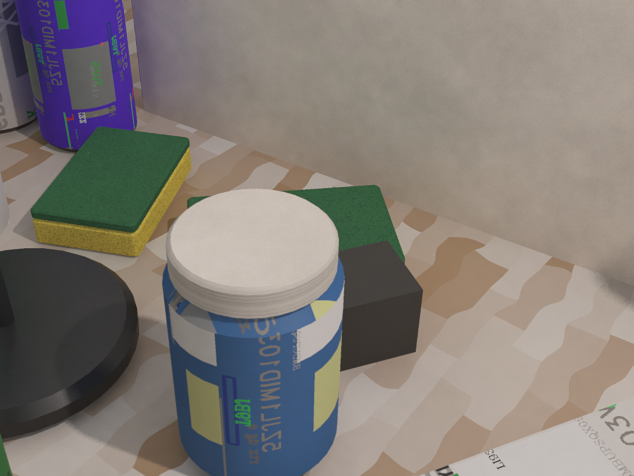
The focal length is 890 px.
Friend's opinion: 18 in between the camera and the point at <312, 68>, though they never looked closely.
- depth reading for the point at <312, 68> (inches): 21.1
